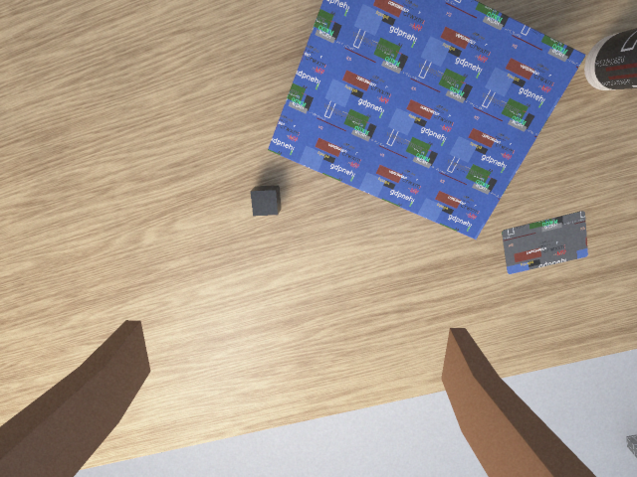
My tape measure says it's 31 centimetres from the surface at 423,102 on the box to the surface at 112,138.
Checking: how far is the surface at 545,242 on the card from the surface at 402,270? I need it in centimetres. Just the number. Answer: 15.5
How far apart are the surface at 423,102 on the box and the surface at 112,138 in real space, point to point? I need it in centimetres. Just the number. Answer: 31
